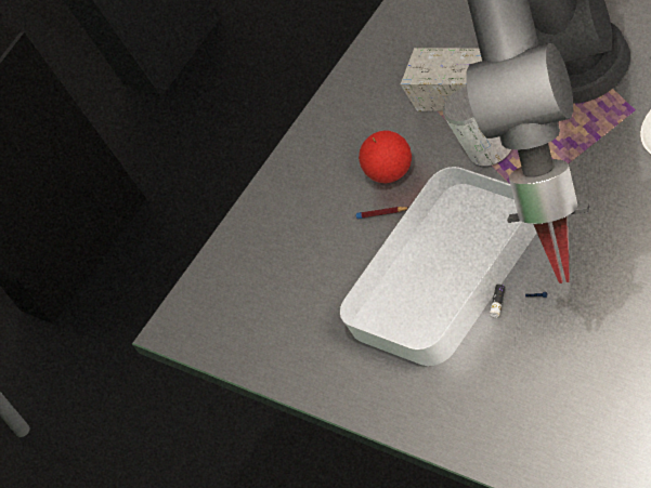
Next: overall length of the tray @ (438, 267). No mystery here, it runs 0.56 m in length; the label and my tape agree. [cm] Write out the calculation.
Real span = 56.0 cm (your figure)
No estimate is needed, so the answer is 56.0 cm.
